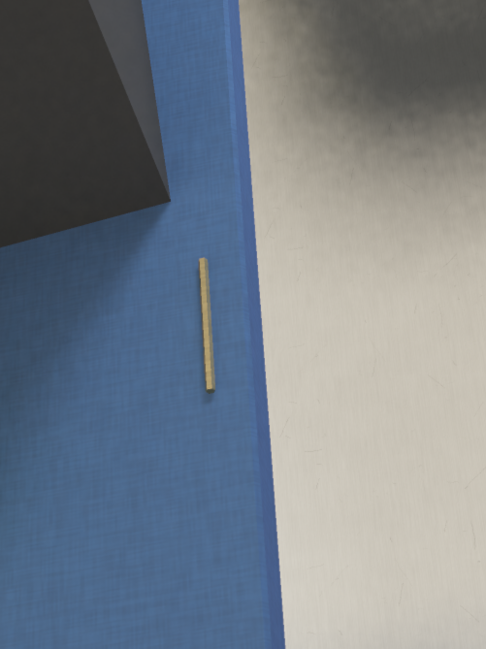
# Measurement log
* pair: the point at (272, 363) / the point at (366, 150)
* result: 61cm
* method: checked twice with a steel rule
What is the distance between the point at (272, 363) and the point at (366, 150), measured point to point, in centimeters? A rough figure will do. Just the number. 61
